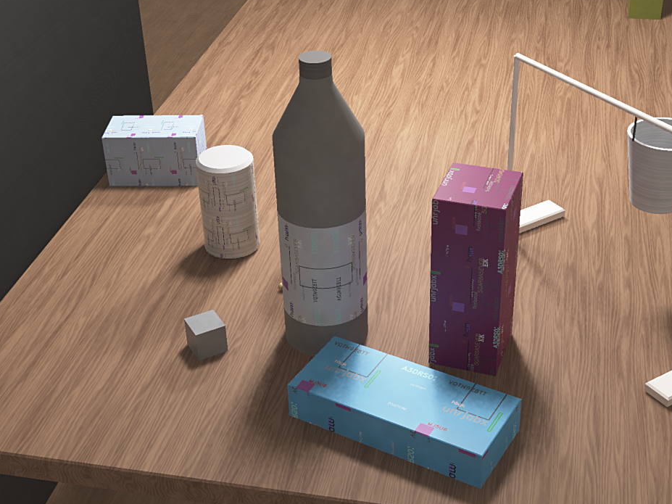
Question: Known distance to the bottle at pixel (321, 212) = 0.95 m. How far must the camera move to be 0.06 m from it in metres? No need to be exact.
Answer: 0.89

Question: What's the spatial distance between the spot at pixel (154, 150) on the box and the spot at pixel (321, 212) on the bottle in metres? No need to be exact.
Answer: 0.43

